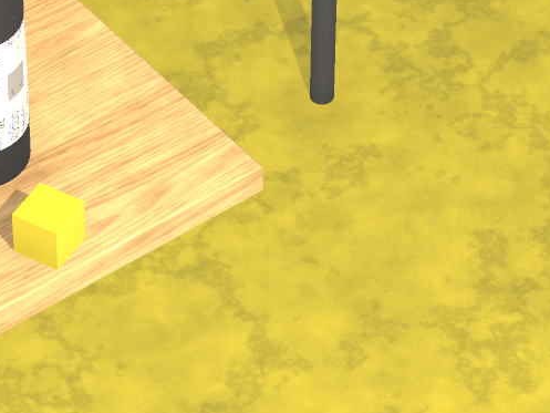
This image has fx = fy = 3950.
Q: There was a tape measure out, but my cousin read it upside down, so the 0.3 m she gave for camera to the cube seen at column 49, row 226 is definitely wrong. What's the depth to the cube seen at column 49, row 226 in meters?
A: 3.1 m
